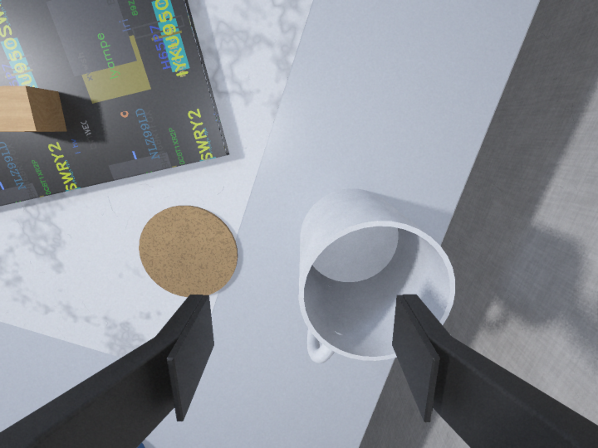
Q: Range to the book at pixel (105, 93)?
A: around 24 centimeters
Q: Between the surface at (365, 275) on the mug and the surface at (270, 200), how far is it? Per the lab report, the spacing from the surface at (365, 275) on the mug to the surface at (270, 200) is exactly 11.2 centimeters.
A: 11.2 centimeters
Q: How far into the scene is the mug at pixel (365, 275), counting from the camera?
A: around 28.9 centimeters
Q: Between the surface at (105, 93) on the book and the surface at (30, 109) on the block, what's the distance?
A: around 5 centimeters
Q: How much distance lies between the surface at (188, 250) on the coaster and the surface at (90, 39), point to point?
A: around 17.9 centimeters
